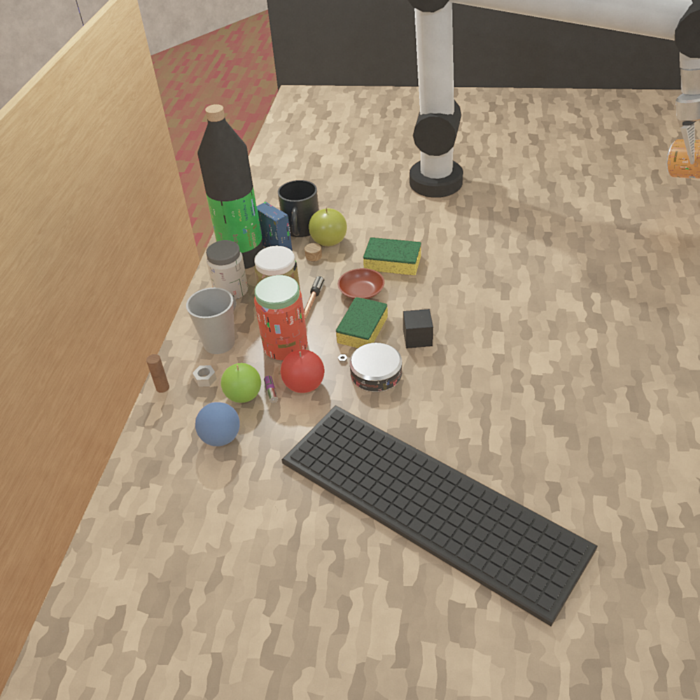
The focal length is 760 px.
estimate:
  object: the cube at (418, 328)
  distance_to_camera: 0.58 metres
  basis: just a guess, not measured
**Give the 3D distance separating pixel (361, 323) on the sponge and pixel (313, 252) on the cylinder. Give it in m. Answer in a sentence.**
The segment joining pixel (361, 323) on the sponge and pixel (313, 252) on the cylinder has a length of 0.24 metres.

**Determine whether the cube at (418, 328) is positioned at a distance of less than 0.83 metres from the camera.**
No

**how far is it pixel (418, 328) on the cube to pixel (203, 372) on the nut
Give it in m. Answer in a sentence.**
A straight line from pixel (418, 328) on the cube to pixel (203, 372) on the nut would be 0.36 metres long.

